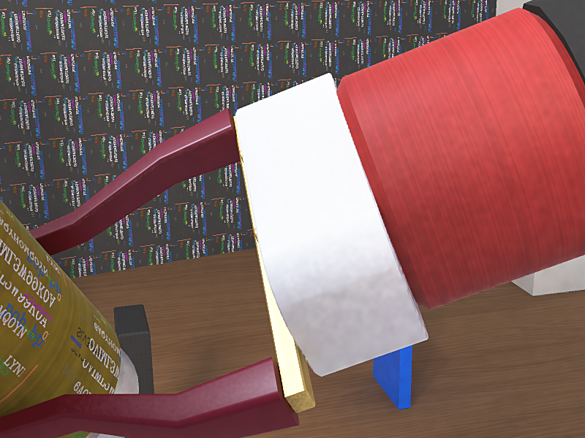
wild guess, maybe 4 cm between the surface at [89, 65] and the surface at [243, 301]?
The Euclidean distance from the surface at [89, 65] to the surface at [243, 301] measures 110 cm.
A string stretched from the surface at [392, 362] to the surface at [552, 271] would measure 107 cm.
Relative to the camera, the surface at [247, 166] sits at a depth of 23 cm.
